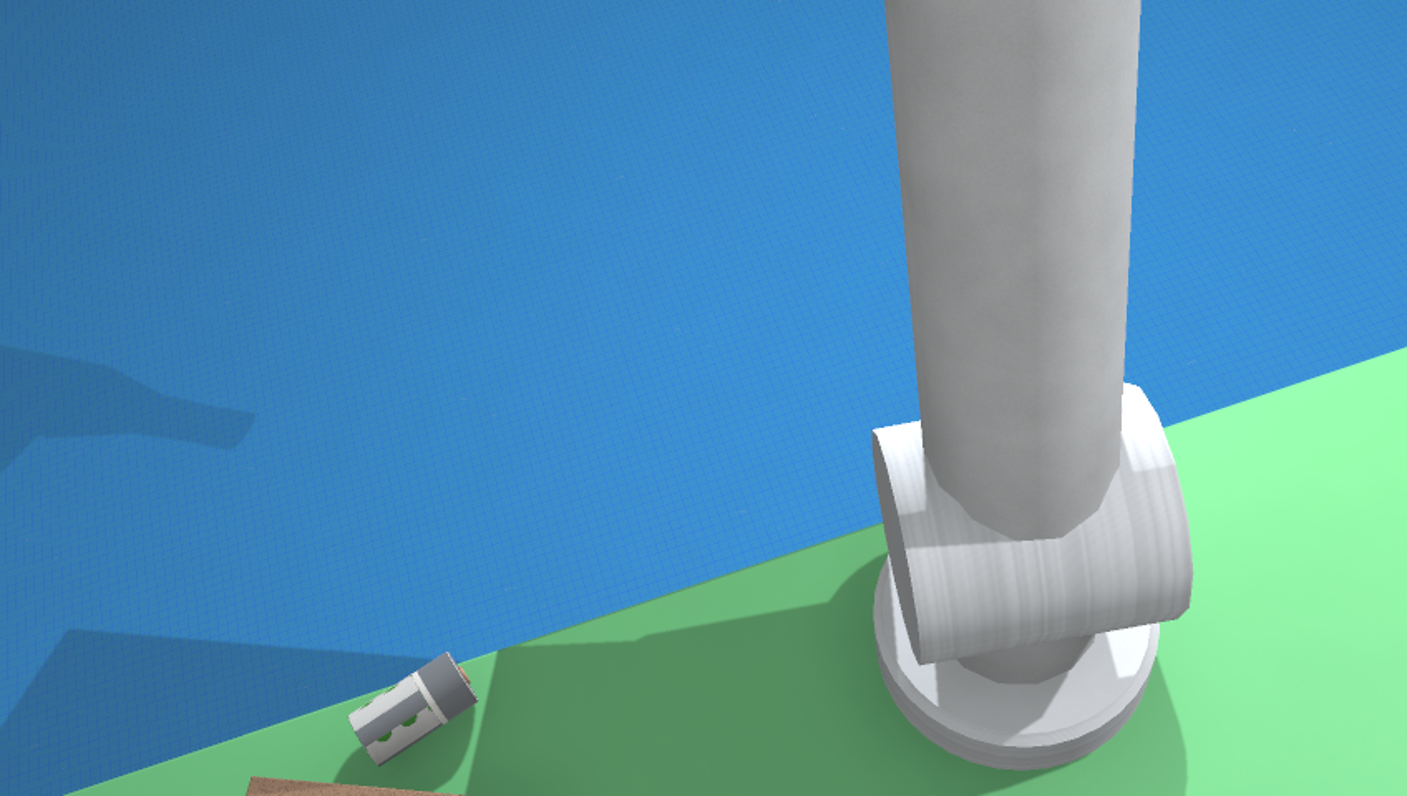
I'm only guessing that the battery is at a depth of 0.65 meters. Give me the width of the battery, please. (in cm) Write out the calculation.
Depth ≈ 61.8 cm
Opposite edges: (397, 683), (429, 733)
Apparent size = √((429 - 397)² + (733 - 683)²) = 59 px
Focal length ≈ 1440 px
Real size = depth × apparent size / focal length = 61.8 × 59 / 1440 = 2.5 cm
